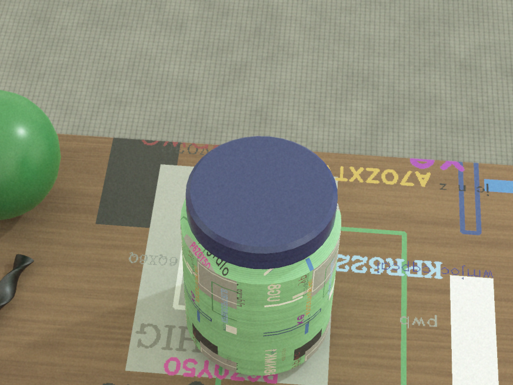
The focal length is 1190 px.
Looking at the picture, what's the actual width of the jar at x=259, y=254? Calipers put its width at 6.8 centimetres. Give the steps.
Actual size = 6.8 cm (as stated)
There's nothing to calculate: the width is 6.8 cm.
